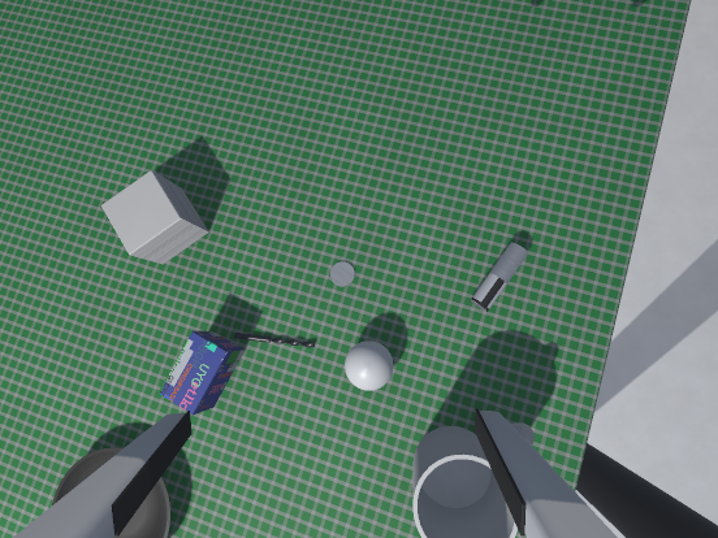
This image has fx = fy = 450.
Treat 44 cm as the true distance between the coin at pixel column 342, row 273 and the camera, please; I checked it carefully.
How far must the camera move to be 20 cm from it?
24 cm
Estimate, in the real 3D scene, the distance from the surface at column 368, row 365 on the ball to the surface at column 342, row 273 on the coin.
9.9 cm
